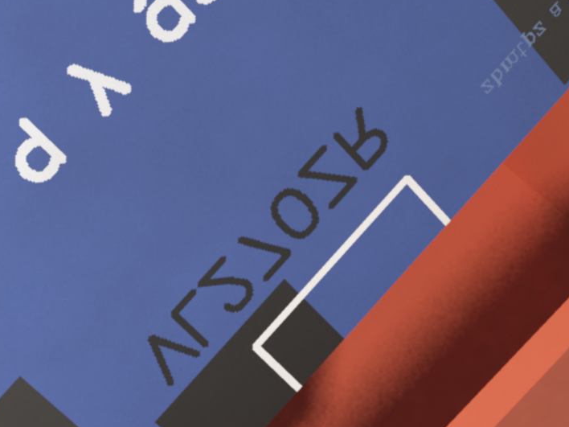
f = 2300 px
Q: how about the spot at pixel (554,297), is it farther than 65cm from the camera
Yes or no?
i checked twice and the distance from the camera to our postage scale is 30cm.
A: Yes.
